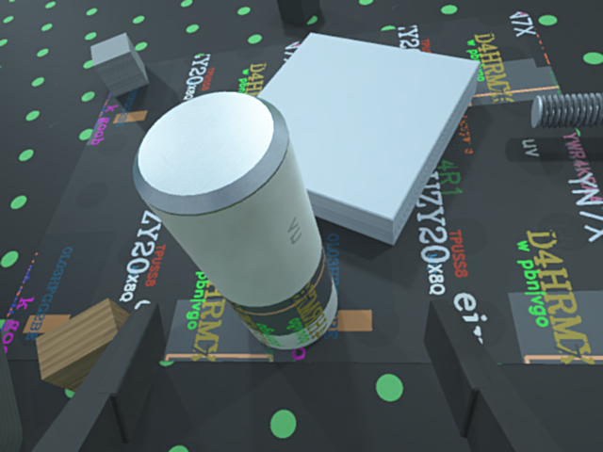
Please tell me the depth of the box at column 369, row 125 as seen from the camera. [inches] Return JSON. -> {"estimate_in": 10.9}
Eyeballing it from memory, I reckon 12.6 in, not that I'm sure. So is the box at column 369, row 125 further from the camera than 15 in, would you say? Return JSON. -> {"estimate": false}
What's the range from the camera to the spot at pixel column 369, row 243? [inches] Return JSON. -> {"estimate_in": 10.2}
